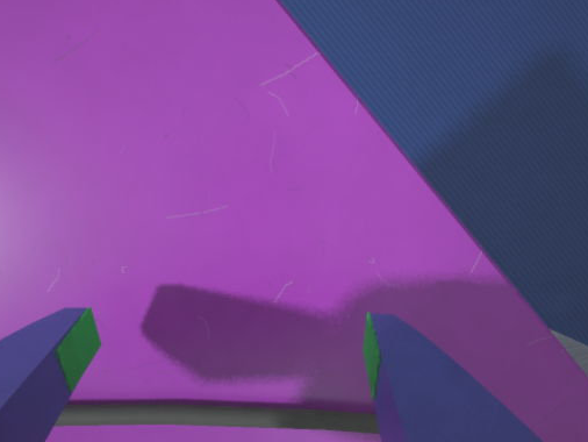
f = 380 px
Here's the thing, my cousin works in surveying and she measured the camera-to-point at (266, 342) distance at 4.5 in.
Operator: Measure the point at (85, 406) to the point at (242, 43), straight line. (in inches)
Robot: Approximately 4.4 in
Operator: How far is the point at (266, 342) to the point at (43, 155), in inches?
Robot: Approximately 3.2 in
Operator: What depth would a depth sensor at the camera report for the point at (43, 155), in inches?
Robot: Approximately 4.1 in
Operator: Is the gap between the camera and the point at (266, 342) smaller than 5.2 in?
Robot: Yep
